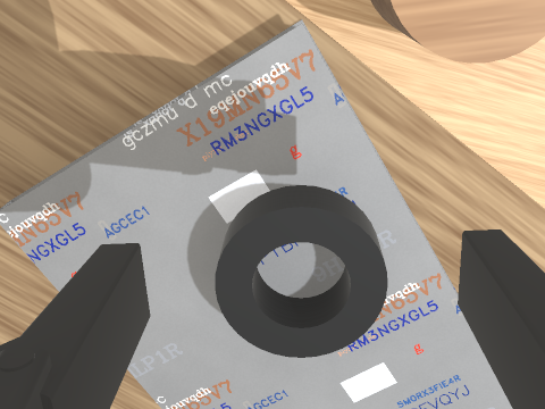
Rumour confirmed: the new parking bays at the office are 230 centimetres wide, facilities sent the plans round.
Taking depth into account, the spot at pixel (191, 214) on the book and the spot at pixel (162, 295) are 3.5 centimetres apart.
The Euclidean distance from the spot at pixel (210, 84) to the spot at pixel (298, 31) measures 3.2 centimetres.
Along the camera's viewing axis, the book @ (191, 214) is 20.1 centimetres out.
